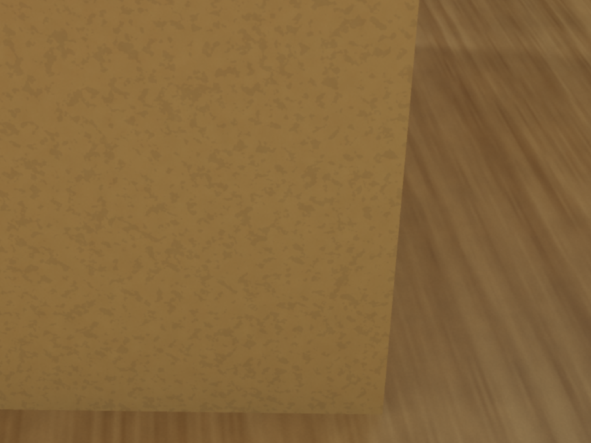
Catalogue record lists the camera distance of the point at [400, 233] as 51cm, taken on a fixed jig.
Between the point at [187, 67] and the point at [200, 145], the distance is 3cm.
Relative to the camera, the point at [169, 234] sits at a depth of 35cm.
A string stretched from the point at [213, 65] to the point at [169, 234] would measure 7cm.
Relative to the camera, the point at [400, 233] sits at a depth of 51cm.
